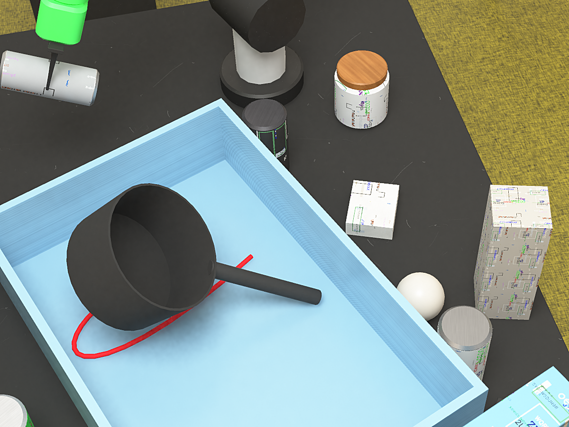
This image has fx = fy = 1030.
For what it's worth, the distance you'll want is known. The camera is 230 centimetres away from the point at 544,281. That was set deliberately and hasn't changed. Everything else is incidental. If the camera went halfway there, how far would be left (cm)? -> 115
